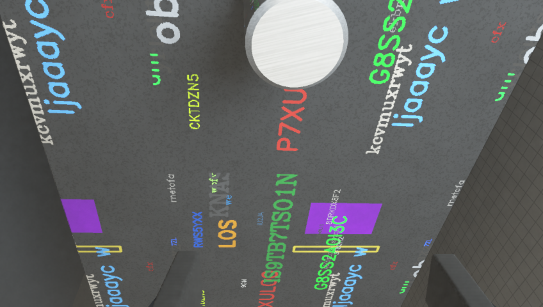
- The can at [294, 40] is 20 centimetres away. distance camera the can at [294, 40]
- 20 centimetres
